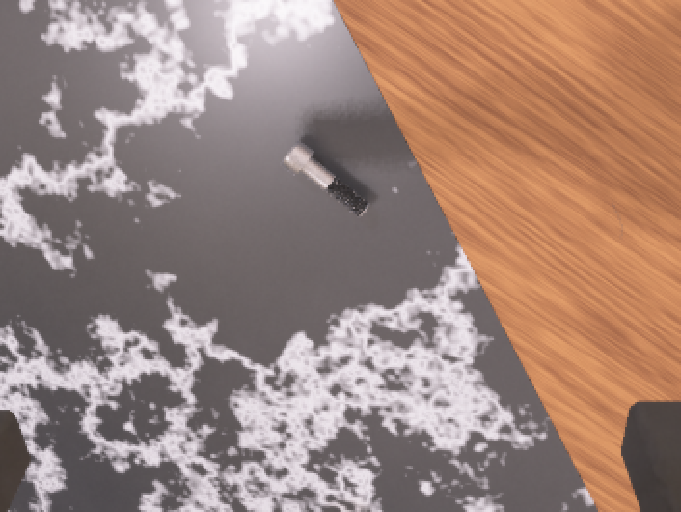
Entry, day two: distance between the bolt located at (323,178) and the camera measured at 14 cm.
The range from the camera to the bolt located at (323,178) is 14 cm.
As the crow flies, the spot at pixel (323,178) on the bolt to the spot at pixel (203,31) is 3.4 cm.
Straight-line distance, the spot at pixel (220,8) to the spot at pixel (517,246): 6.9 cm.
